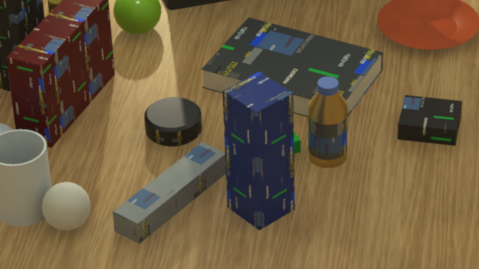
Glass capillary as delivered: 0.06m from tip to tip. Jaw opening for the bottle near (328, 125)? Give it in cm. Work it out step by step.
Depth ≈ 244.5 cm
Edges: (308, 122), (347, 122)
Apparent size = 347 − 308 = 39 px
Focal length ≈ 1700 px
Physical size = depth × apparent size / focal length = 244.5 × 39 / 1700 = 5.6 cm
